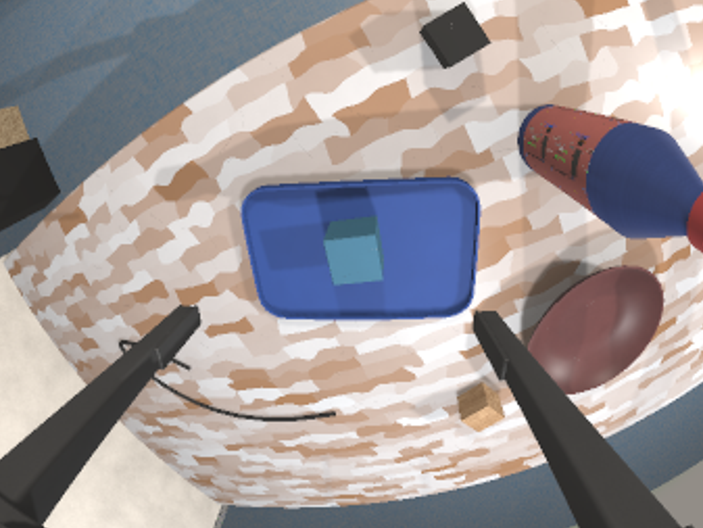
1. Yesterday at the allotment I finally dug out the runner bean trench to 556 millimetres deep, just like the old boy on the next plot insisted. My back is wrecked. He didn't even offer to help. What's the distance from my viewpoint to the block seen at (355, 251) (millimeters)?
299 millimetres
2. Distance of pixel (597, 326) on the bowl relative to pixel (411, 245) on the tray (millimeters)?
269 millimetres
